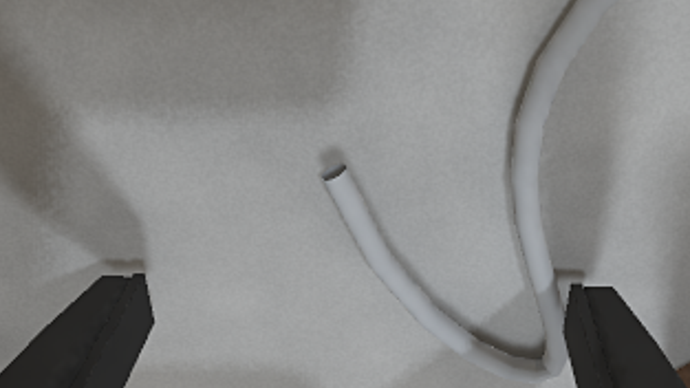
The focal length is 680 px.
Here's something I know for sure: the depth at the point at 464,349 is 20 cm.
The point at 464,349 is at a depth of 20 cm.
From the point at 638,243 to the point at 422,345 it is 7 cm.
